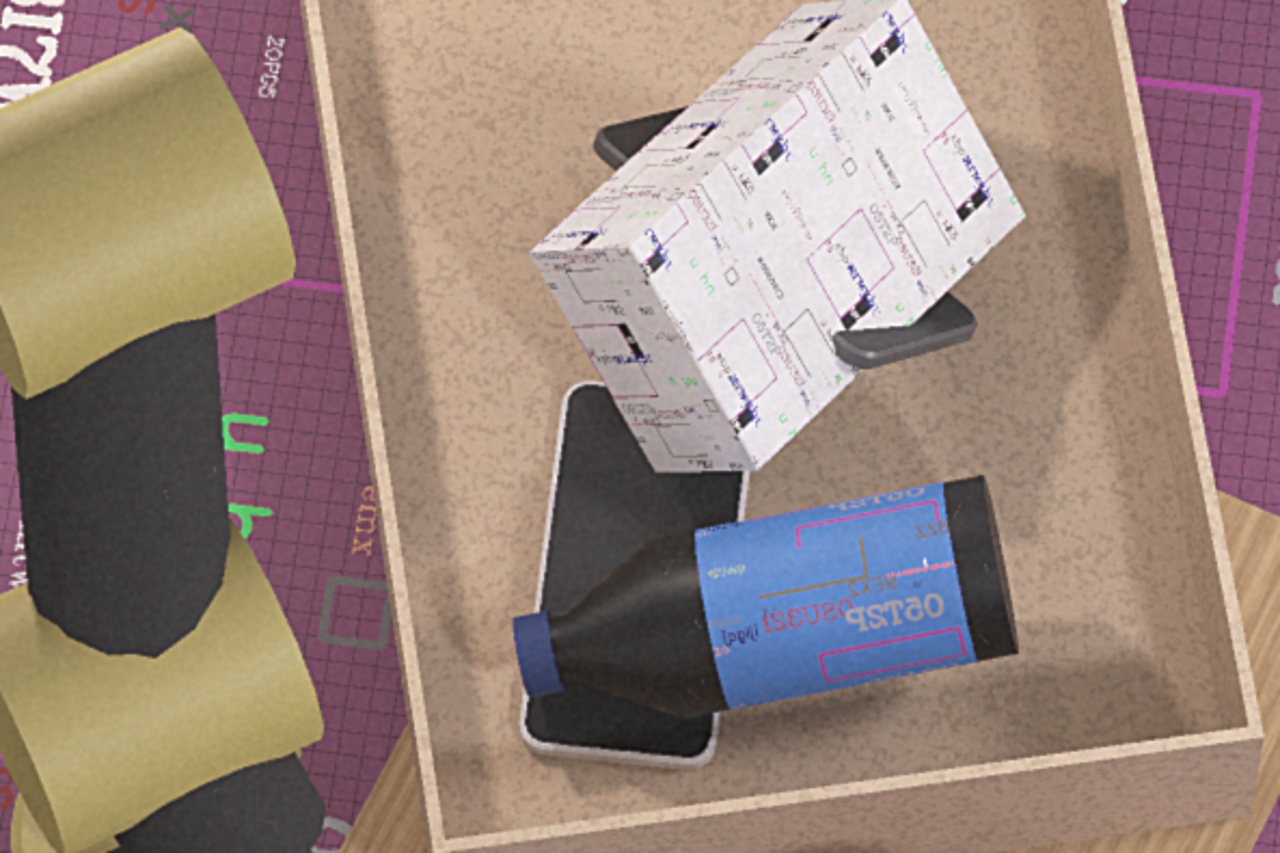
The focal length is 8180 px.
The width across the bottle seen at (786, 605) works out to 0.07m.
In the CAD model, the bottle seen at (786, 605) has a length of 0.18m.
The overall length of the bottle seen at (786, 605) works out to 0.18m.
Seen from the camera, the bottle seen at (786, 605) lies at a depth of 2.94m.
